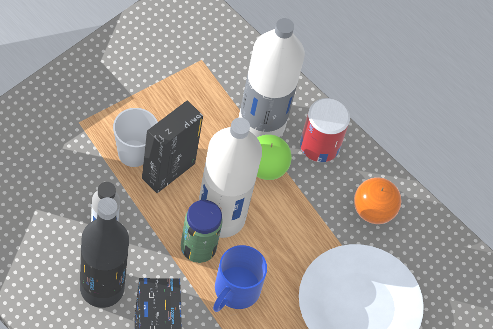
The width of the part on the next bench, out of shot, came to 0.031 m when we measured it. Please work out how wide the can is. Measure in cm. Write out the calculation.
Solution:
Distance ≈ 253.9 cm
Opposite edges: (305, 123), (343, 136)
Apparent span = √((343 - 305)² + (136 - 123)²) = 40 px
Focal length ≈ 1450 px
Physical span = distance · apparent span / focal length = 253.9 · 40 / 1450 = 7.0 cm
